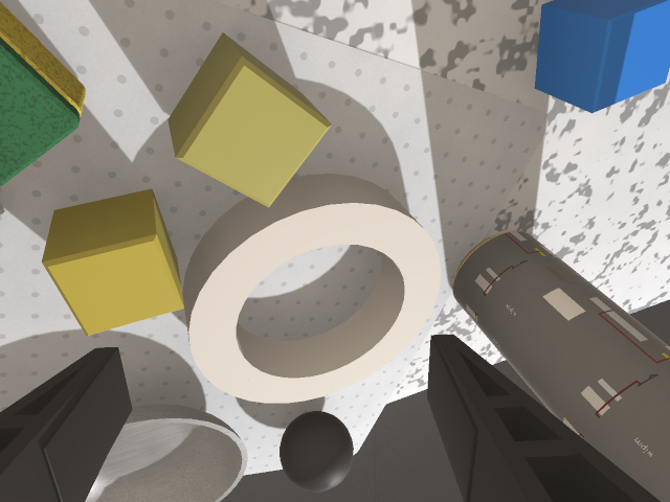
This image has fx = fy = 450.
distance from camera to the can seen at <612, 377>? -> About 0.167 m
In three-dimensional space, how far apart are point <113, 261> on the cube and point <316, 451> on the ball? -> About 0.159 m
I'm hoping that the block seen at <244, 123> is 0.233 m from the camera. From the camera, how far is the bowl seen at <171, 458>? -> About 0.244 m
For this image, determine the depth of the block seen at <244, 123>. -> About 0.122 m
